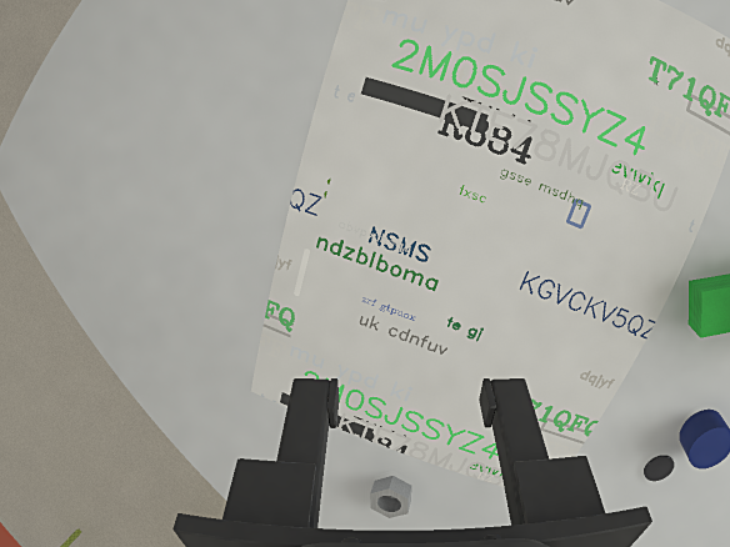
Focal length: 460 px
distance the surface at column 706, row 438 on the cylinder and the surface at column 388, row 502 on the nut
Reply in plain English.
The Euclidean distance from the surface at column 706, row 438 on the cylinder to the surface at column 388, row 502 on the nut measures 21.1cm.
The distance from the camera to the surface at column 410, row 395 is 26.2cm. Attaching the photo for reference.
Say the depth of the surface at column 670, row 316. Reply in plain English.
The distance between the lens and the surface at column 670, row 316 is 20.9cm.
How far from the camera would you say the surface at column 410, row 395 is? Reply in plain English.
The distance between the lens and the surface at column 410, row 395 is 26.2cm.
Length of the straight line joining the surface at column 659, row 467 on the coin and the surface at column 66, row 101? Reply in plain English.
Between the surface at column 659, row 467 on the coin and the surface at column 66, row 101, the distance is 47.2cm.
